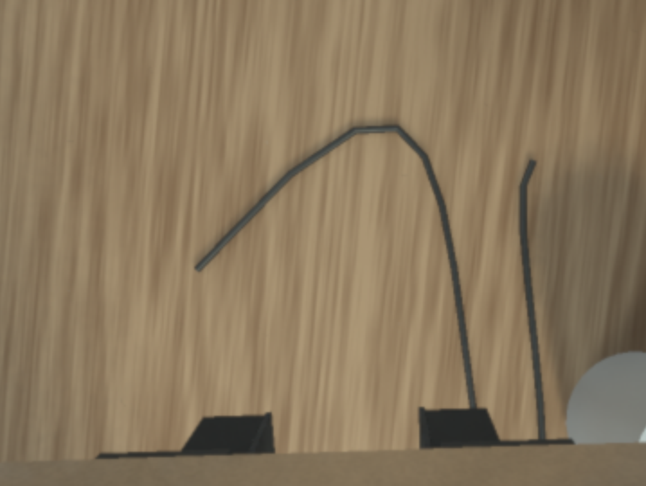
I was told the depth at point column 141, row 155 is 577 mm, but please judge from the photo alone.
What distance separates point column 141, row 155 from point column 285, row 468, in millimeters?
257 mm
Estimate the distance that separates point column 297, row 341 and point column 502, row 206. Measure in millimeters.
122 mm
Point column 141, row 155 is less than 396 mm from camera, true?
yes
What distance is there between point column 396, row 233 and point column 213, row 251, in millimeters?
91 mm
